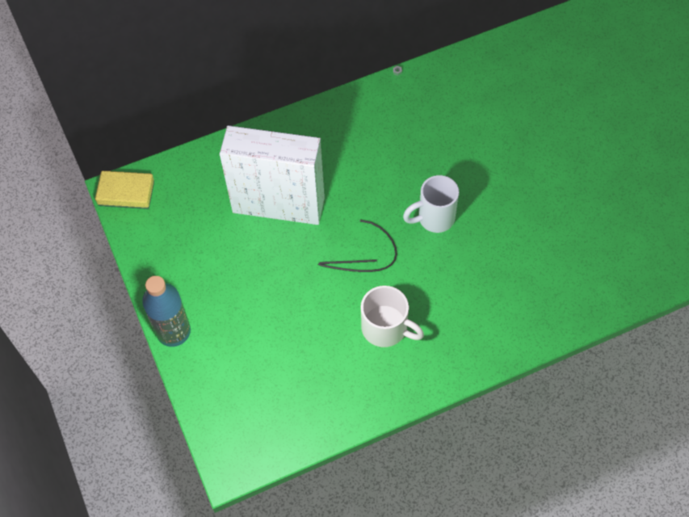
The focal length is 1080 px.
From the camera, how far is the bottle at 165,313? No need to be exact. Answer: 1.8 m
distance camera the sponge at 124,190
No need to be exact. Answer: 2 m
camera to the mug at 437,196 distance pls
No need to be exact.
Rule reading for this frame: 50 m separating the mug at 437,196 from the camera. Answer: That 50 m doesn't fit this picture. I'd estimate 2 m.
